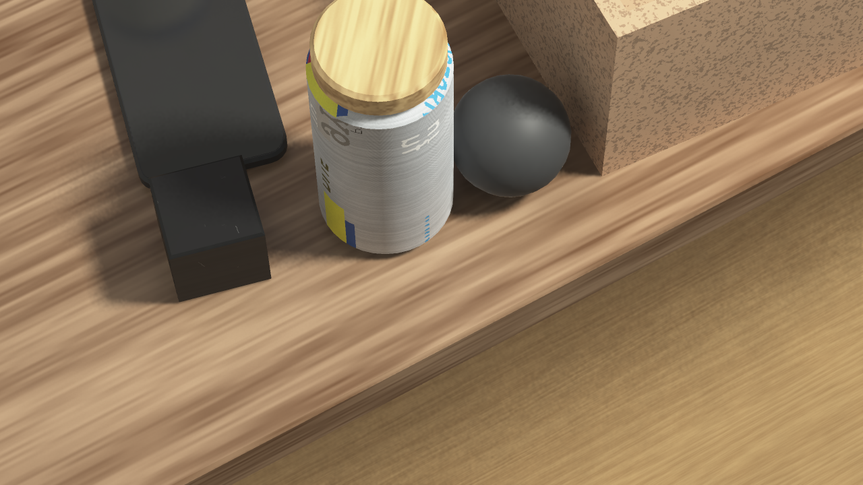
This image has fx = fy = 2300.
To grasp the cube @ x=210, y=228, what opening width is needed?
4.5 centimeters

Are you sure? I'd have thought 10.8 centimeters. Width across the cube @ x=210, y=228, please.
4.5 centimeters

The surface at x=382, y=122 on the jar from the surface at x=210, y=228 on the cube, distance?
11.1 centimeters

